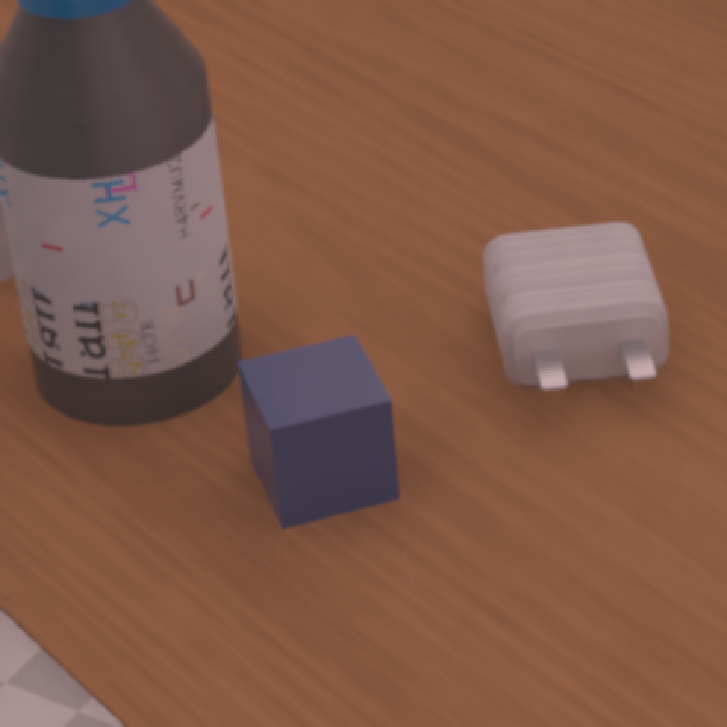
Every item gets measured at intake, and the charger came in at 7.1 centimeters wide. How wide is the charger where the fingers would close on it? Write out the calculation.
True size = 7.1 cm (as stated)
So the width is 7.1 cm.
